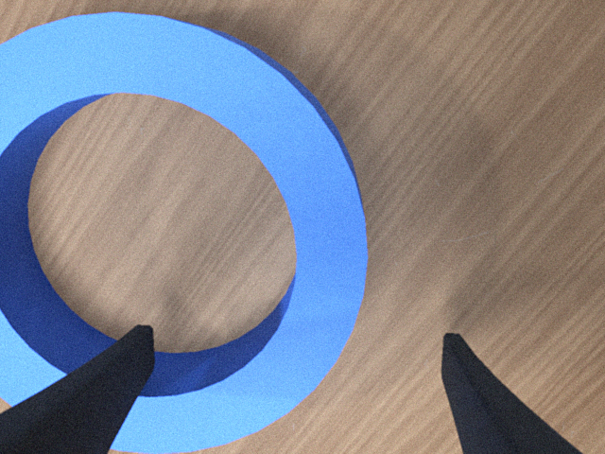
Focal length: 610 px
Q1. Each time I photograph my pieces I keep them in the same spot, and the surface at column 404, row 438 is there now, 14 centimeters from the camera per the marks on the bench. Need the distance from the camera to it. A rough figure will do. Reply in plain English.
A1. Along the camera's viewing axis, the surface at column 404, row 438 is 14 centimeters out.

